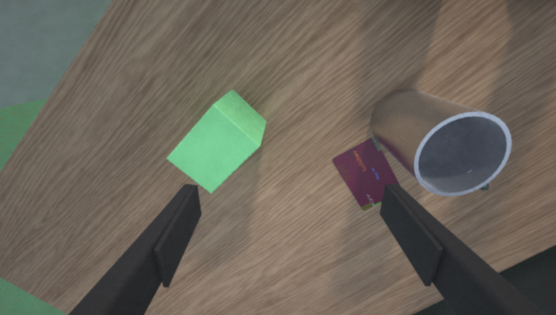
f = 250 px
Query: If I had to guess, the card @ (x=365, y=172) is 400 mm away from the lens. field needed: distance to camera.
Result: It's about 301 mm away.
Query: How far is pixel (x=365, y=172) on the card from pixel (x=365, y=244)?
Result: My estimate is 111 mm.
